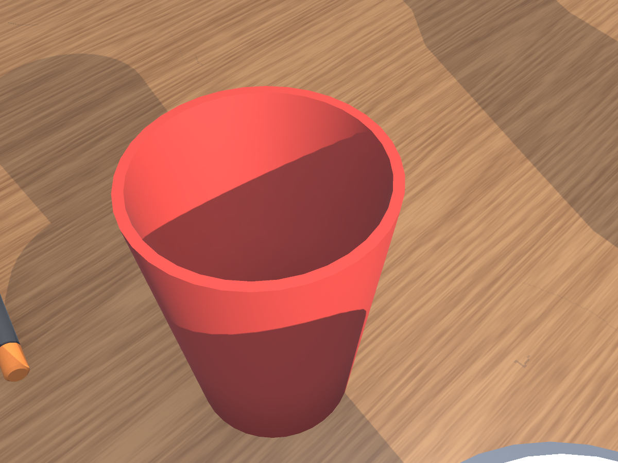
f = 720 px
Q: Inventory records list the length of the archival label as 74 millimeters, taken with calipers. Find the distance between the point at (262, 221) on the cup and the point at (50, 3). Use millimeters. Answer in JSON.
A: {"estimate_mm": 260}
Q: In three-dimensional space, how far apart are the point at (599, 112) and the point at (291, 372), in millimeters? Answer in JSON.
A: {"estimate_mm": 230}
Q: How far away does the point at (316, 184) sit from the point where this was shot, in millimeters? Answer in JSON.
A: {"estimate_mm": 223}
